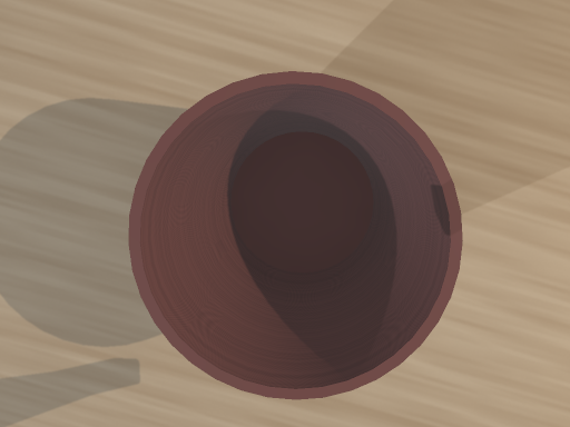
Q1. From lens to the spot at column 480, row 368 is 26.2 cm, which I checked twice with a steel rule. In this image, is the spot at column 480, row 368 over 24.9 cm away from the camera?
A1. yep

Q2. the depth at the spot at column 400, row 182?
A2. The depth is 20.4 cm.

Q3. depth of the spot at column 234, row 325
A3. 20.1 cm from the camera.

